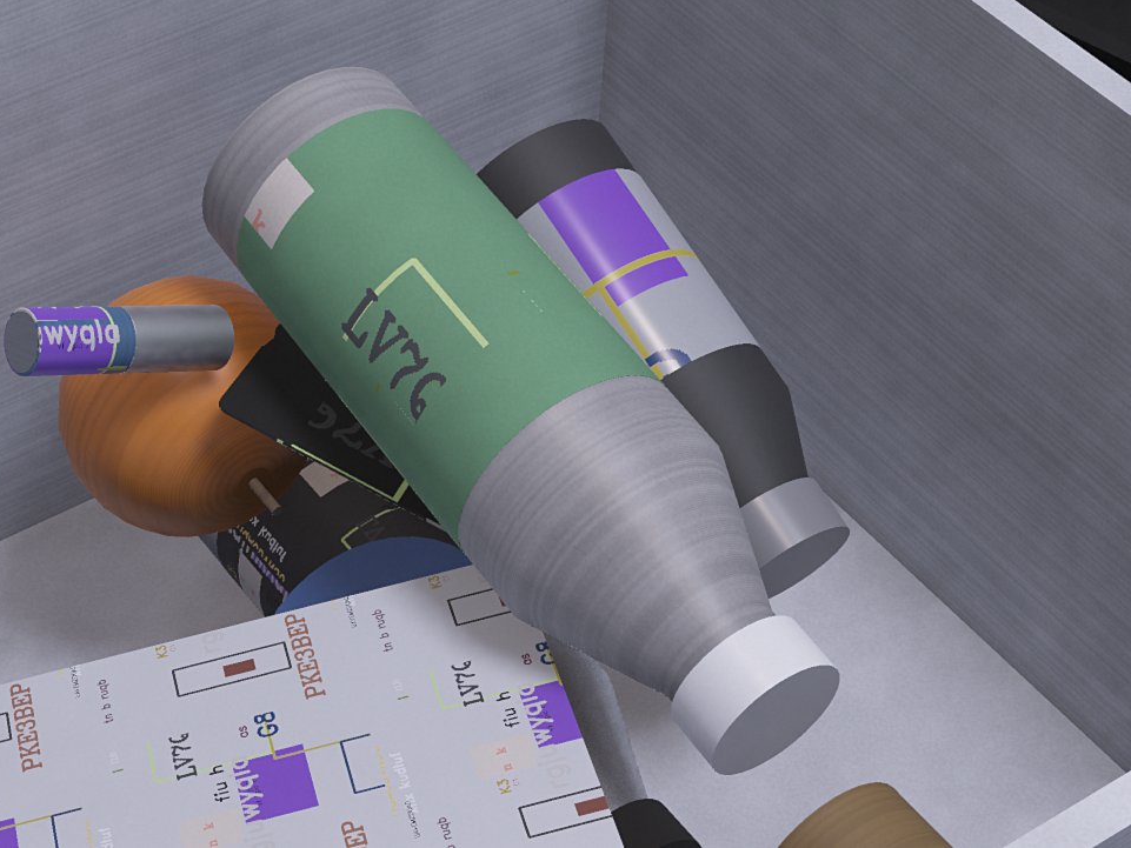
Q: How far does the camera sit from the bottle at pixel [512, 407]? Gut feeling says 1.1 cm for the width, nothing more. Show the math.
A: Physical span ≈ 5.2 cm
Edges: (430, 509), (623, 339)
Span in pixels = sqrt((623 - 430)^2 + (509 - 339)^2) = 257 px
Focal length ≈ 2730 px
Distance from the camera = focal length * physical span / span in pixels = 2730 * 5.2 / 257 = 55.2 cm
